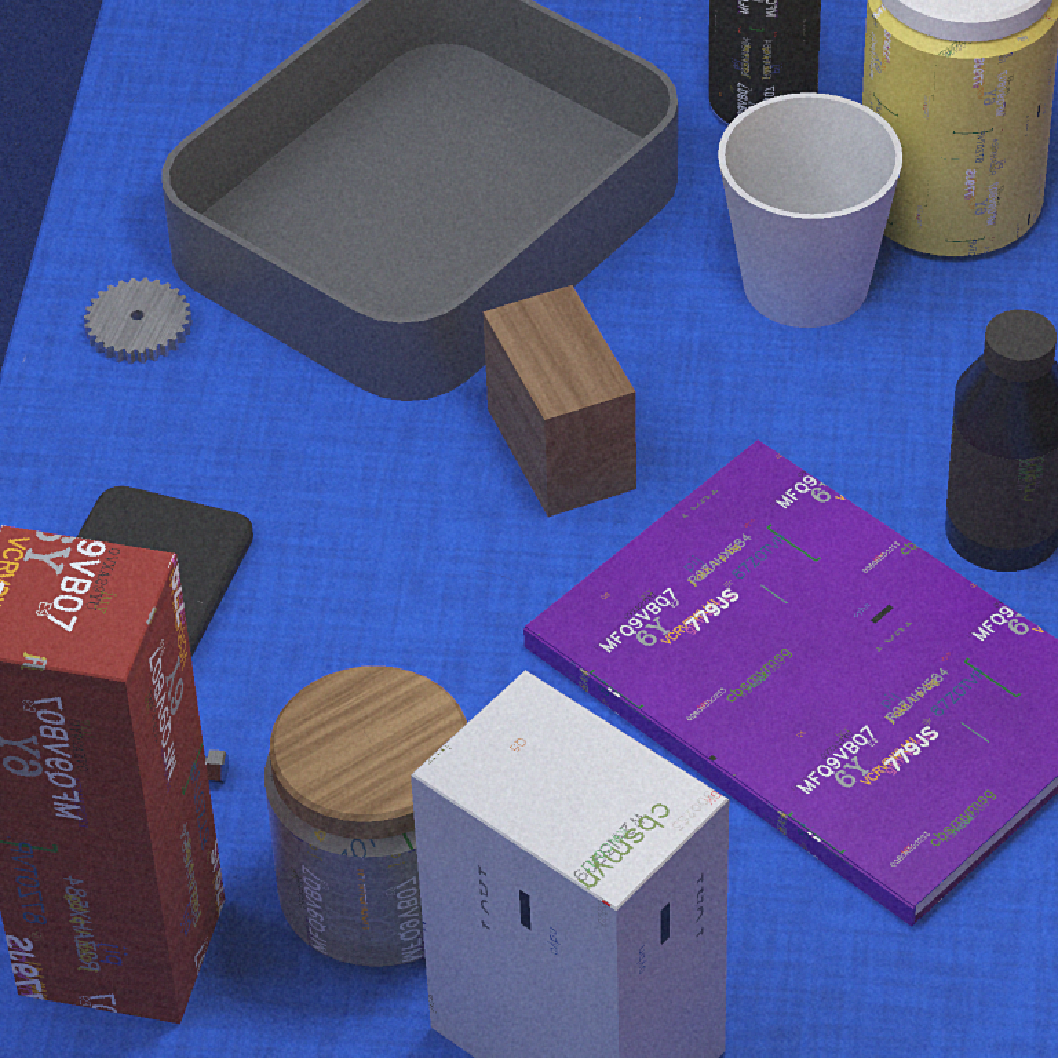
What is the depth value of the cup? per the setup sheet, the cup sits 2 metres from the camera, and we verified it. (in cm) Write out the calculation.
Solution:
Distance ≈ 200.0 cm (from the question)
So the depth is 200.0 cm.
